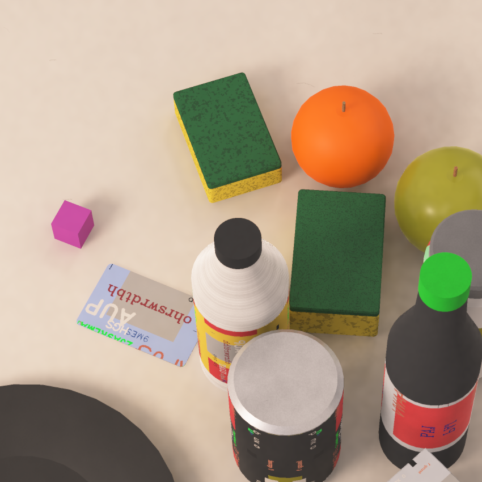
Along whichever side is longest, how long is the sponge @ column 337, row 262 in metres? 0.102
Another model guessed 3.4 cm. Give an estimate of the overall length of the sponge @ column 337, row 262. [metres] 0.102
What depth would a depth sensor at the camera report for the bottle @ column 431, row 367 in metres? 1.103
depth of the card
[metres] 1.298
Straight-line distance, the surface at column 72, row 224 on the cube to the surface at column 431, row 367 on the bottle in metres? 0.33
